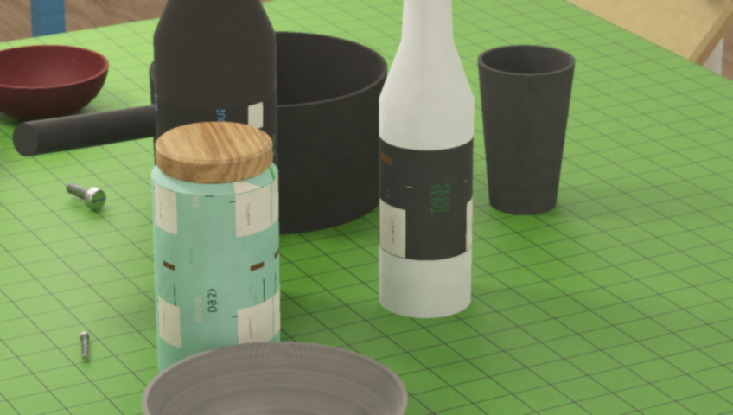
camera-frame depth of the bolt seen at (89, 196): 1.74 metres
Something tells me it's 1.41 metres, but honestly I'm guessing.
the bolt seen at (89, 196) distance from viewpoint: 1.74 metres
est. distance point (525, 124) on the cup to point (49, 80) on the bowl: 0.45 metres
